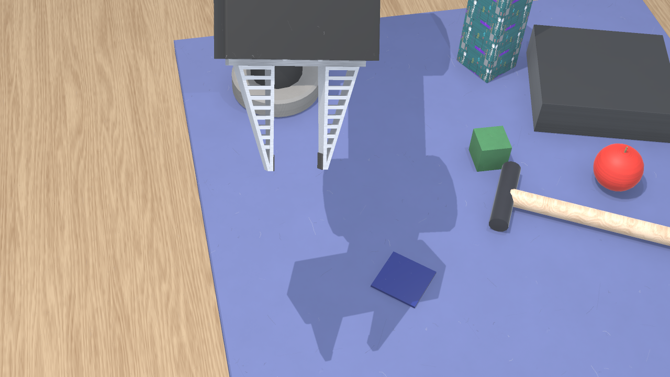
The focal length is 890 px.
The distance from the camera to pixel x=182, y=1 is 264.7 centimetres.
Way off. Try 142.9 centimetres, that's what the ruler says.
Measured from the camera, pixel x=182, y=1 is 142.9 centimetres away.
